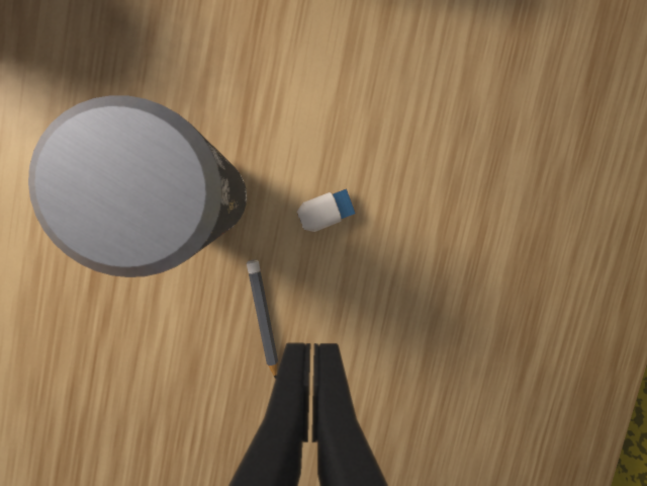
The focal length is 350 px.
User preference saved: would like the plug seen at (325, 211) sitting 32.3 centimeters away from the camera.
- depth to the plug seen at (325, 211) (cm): 23
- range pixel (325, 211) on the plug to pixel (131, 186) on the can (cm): 14.1
